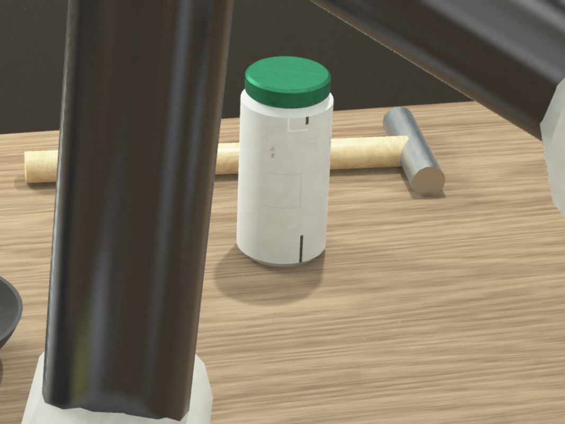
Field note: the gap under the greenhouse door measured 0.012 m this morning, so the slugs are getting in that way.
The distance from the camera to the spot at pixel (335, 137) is 1.67 m.
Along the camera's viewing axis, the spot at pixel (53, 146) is 1.63 m out.
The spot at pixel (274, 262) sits 1.46 m from the camera.
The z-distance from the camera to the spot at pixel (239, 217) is 1.47 m.
